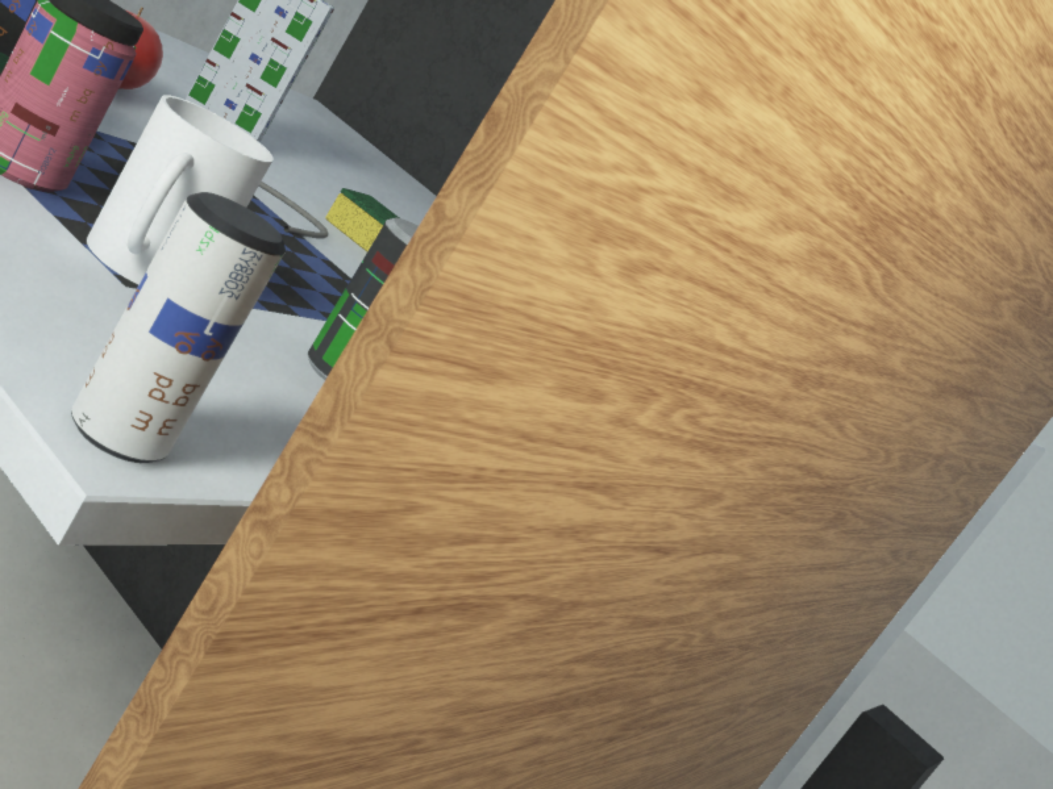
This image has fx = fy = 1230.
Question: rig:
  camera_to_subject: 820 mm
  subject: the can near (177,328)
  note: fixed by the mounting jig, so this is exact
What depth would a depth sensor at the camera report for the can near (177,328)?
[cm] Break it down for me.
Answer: Distance ≈ 82.0 cm (as stated)
So the depth is 82.0 cm.
